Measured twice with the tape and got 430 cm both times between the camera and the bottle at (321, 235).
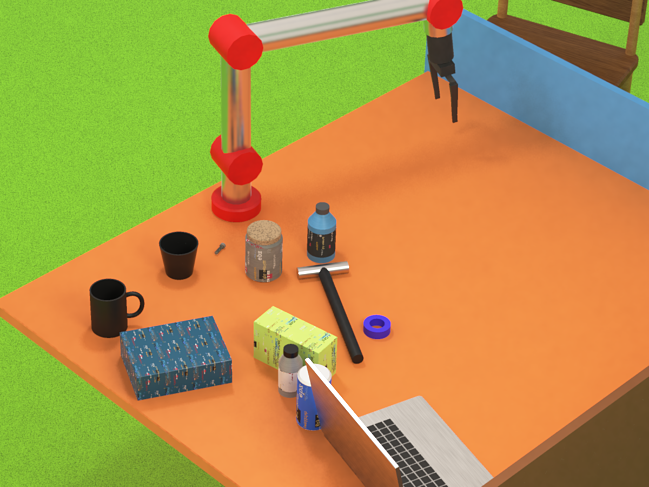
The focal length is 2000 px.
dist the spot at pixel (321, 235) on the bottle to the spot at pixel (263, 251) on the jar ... 15 cm.
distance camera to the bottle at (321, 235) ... 430 cm.
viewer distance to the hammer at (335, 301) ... 420 cm.
